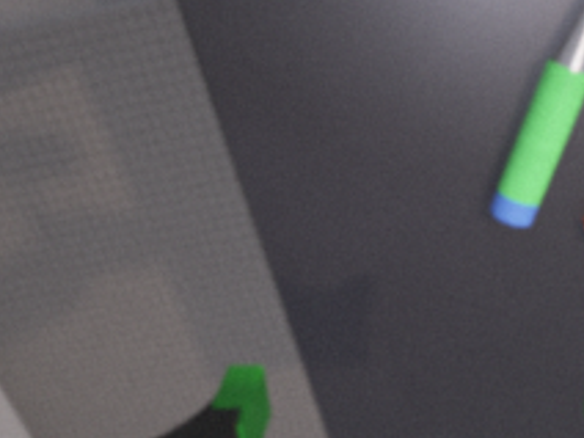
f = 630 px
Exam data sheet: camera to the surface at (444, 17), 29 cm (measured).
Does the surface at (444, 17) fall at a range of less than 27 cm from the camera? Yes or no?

no

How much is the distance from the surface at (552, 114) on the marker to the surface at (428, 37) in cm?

Straight line: 7 cm.

